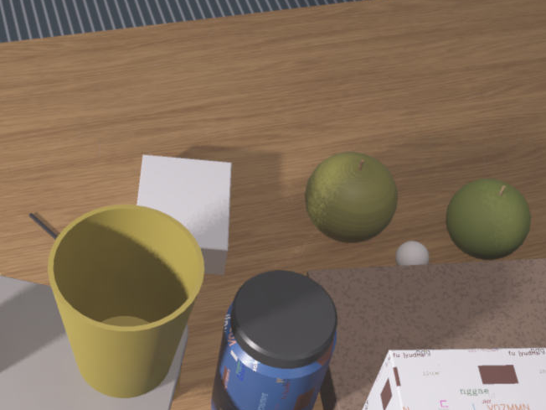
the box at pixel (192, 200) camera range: 30.2 inches
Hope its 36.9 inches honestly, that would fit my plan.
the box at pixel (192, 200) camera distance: 30.2 inches
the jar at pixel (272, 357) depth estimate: 22.7 inches
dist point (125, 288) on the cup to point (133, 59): 14.6 inches
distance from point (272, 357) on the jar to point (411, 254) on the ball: 9.2 inches
